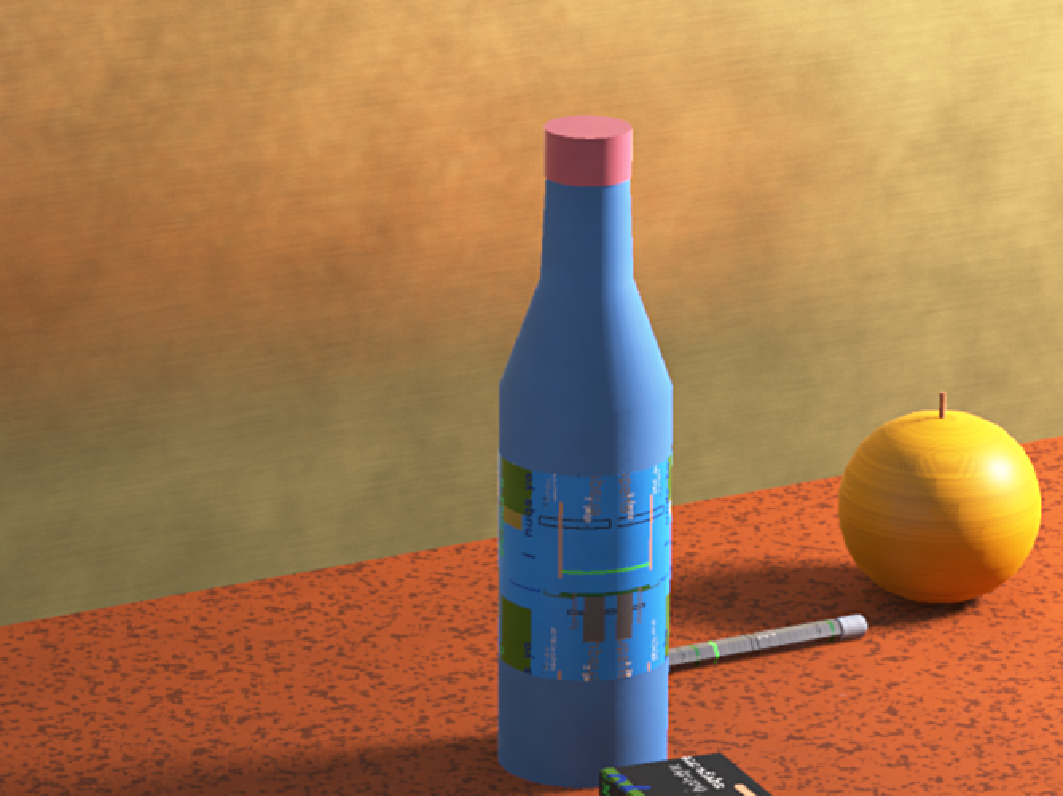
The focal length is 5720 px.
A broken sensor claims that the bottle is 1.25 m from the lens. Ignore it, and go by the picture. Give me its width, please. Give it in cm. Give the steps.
Depth ≈ 197.8 cm
Opposite edges: (498, 451), (669, 452)
Span in pixels = √((669 − 498)² + (452 − 451)²) = 171 px
Physical span = depth × span in pixels ÷ focal length = 197.8 × 171 ÷ 5720 = 5.9 cm
